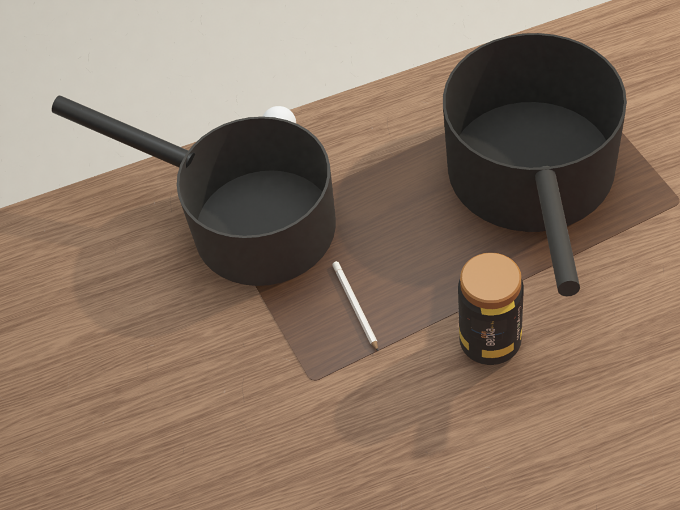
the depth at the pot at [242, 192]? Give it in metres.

1.56 metres.

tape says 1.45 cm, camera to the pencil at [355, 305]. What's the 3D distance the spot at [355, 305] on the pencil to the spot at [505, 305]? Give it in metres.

0.2 metres.

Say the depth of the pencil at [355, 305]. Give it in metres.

It looks closer to 1.45 metres, so I'd double-check that 1.45 cm.

